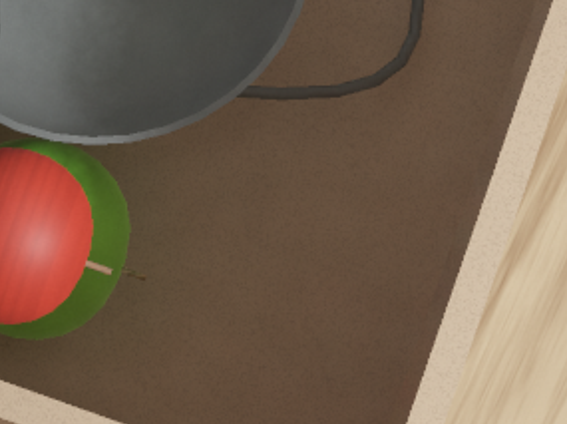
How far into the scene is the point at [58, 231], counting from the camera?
About 110.6 centimeters from the camera.

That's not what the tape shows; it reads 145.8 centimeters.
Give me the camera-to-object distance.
145.8 centimeters.

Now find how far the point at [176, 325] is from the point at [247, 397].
It comes to 5.4 centimeters.

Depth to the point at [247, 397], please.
That's 162.8 centimeters.

